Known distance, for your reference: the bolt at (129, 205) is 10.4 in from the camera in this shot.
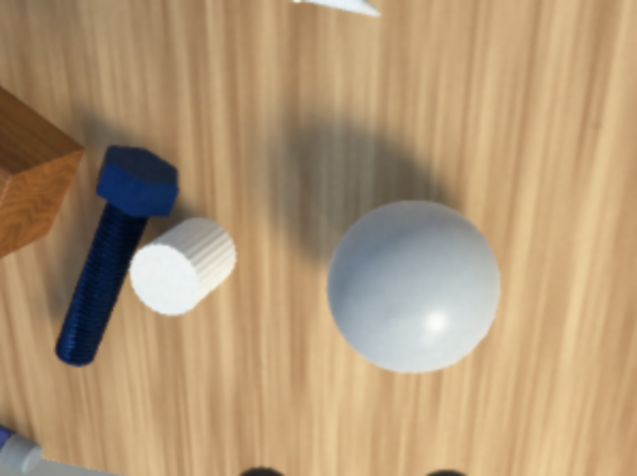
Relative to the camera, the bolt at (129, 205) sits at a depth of 10.4 in.
